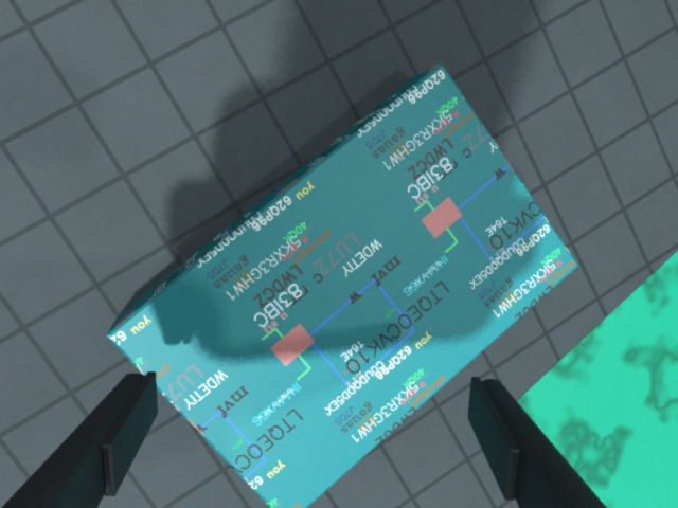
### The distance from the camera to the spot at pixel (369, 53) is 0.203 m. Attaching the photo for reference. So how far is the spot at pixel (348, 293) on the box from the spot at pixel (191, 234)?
0.056 m

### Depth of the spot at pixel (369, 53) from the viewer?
0.203 m

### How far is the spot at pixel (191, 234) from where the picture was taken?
0.196 m

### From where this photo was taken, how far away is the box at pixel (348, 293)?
0.182 m

